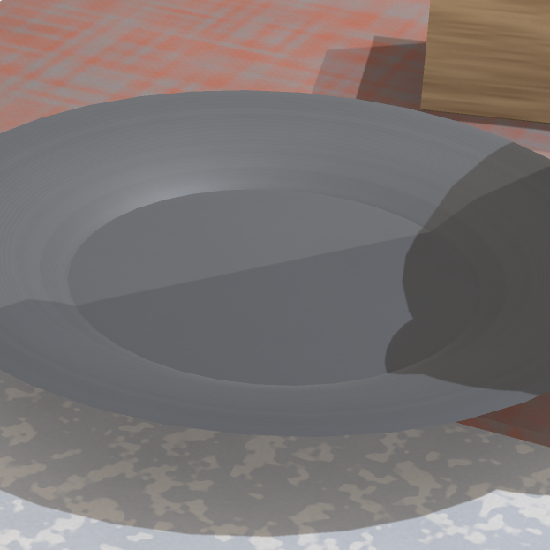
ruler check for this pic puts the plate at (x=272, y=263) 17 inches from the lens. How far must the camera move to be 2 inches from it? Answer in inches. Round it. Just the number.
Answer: 15
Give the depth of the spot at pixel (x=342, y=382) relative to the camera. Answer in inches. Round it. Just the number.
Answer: 15
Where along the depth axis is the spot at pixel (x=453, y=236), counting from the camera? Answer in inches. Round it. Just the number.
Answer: 18
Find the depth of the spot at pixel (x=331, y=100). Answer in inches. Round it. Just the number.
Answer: 19
